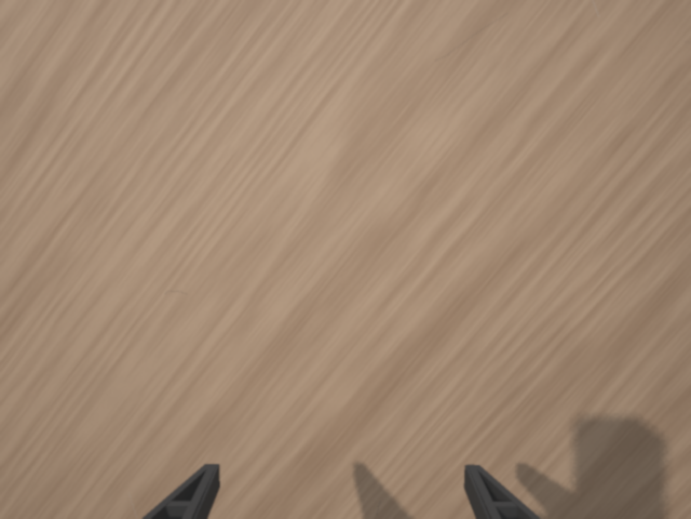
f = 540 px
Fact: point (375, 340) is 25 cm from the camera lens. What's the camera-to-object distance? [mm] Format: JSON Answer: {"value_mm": 250}
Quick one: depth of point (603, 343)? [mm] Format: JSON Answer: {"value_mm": 250}
